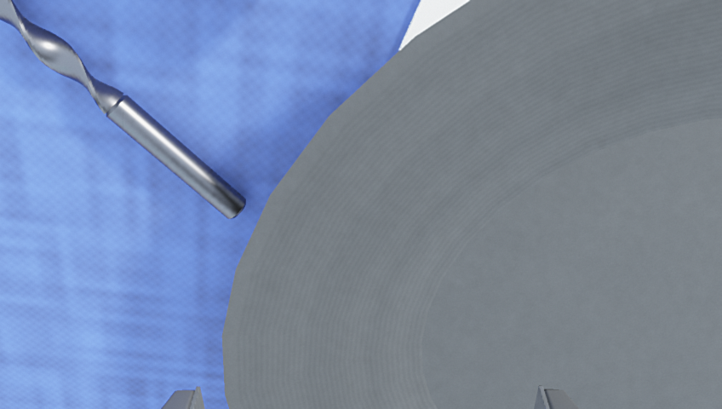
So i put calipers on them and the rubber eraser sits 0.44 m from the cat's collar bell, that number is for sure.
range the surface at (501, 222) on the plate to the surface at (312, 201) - 0.05 m
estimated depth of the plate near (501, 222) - 0.14 m
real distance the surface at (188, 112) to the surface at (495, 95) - 0.06 m
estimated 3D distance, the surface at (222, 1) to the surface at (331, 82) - 0.03 m
